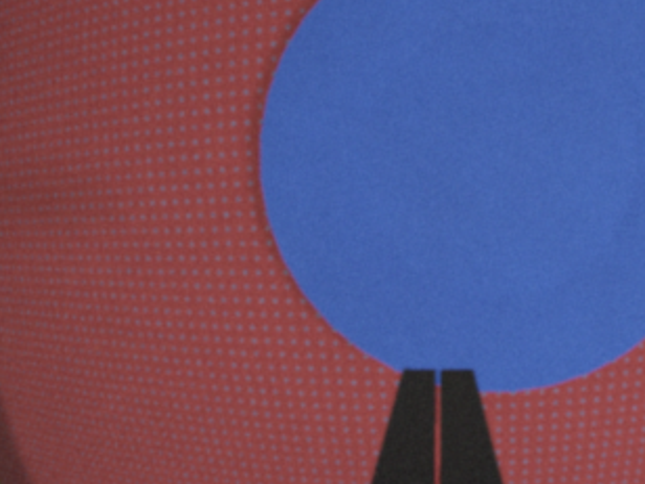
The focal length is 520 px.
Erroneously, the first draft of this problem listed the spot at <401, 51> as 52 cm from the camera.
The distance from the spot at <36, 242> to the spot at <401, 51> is 30 cm.
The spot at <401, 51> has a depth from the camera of 26 cm.
